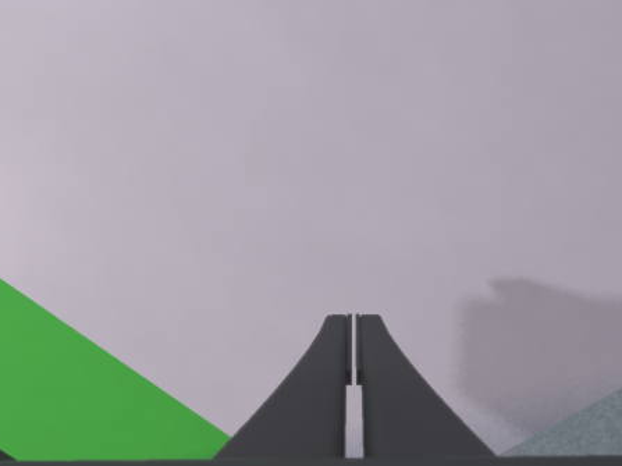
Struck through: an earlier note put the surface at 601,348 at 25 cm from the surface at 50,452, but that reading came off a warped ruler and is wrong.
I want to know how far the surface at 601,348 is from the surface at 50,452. 34.1 cm
